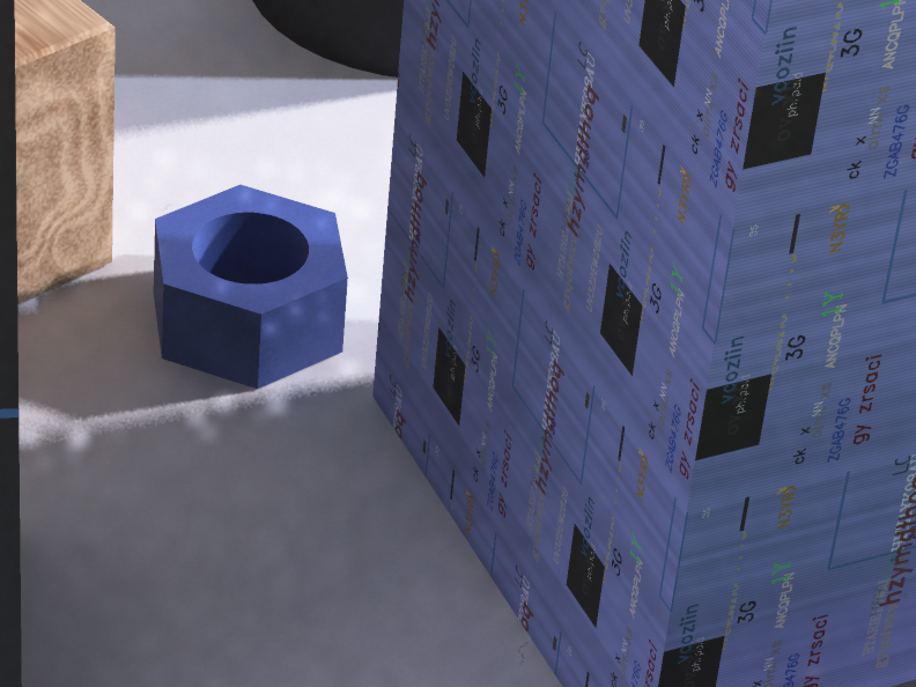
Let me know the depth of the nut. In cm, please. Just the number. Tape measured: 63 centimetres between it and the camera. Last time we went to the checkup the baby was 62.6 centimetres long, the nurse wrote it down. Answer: 63
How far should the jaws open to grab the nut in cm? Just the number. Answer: 3.5
